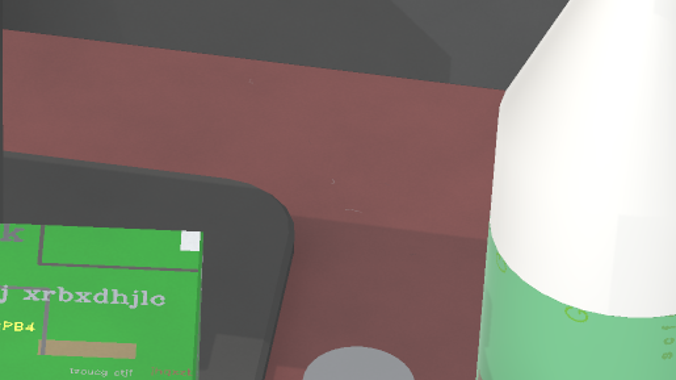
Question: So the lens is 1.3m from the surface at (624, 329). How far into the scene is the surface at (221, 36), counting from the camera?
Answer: 1.41m

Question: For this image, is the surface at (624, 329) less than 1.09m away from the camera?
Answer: no

